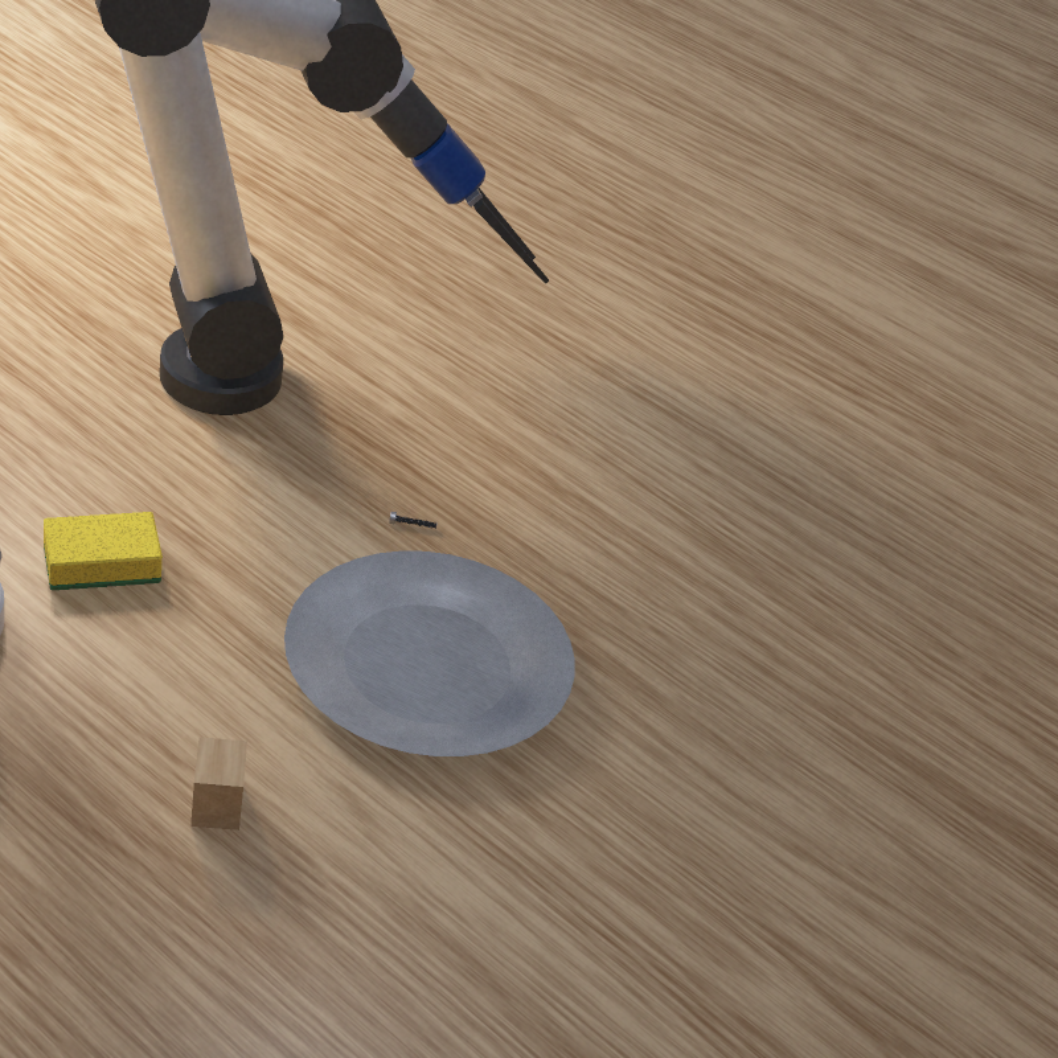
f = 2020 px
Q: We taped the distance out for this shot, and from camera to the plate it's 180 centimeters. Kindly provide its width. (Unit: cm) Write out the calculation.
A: Depth ≈ 180.0 cm (as stated)
Endpoints: (289, 618), (570, 688)
Span in pixels = √((570 - 289)² + (688 - 618)²) = 290 px
Actual span = depth · span in pixels / focal length = 180.0 · 290 / 2020 = 25.8 cm
